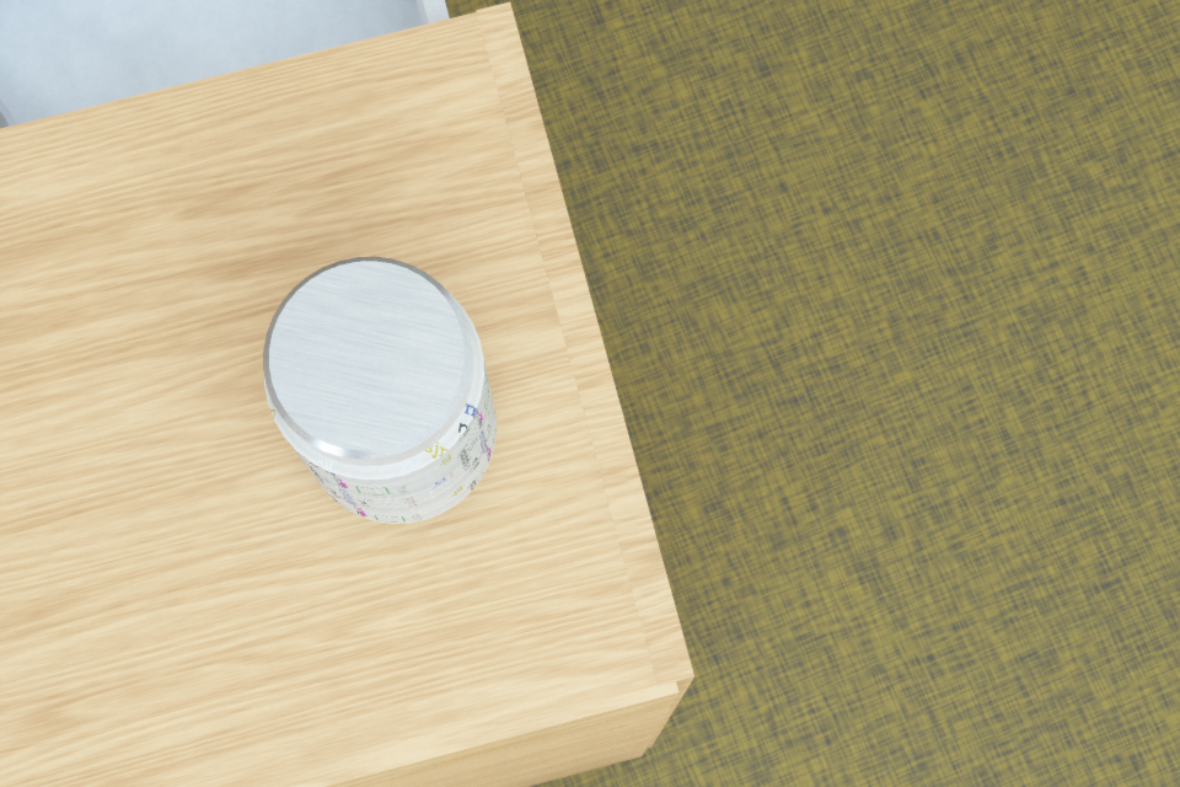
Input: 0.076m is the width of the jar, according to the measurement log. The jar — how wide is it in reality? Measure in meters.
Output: 0.076m.
